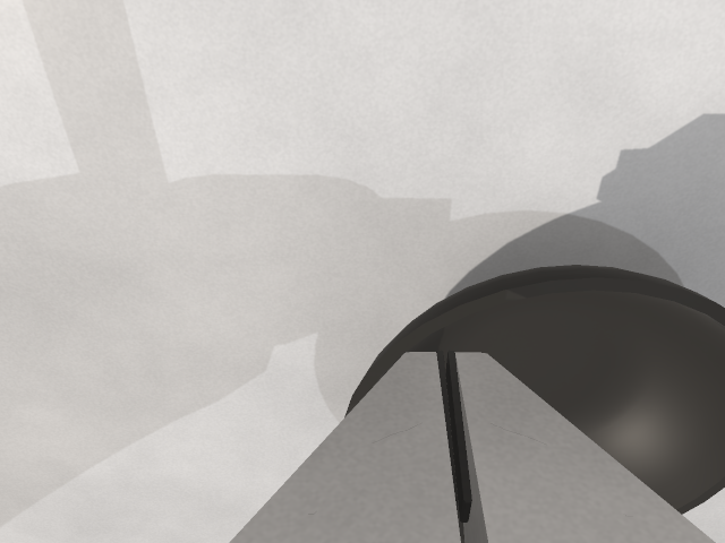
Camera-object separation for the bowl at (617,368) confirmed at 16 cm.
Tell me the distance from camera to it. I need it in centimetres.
16 cm
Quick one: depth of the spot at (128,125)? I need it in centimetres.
12.7 cm
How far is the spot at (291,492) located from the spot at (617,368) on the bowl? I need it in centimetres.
11.5 cm
